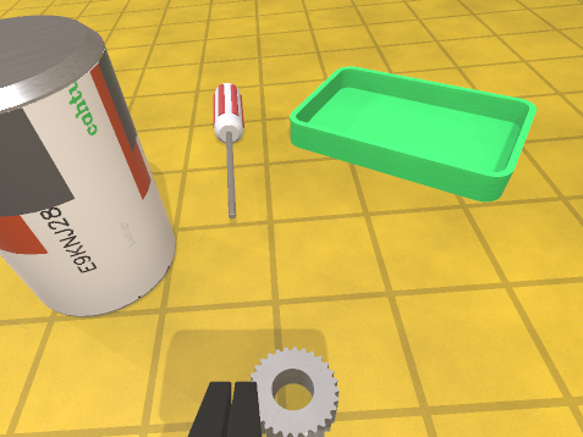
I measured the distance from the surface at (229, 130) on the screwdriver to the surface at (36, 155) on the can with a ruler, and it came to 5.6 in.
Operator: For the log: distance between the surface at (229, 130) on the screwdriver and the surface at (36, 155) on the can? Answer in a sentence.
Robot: I get 5.6 in.
